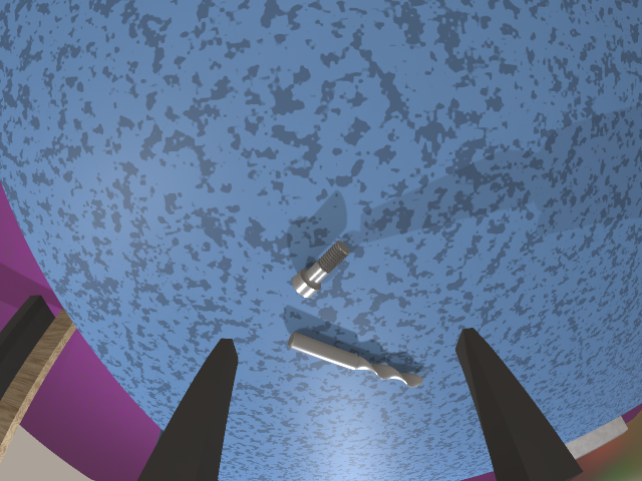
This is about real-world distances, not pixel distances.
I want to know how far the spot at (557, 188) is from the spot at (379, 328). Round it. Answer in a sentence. Taking depth into account, the spot at (557, 188) and the spot at (379, 328) are 15 cm apart.
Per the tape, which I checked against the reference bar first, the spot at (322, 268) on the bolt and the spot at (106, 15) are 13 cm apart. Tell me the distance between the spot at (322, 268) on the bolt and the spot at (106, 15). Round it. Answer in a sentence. Measured point to point, the spot at (322, 268) on the bolt and the spot at (106, 15) are 13 cm apart.
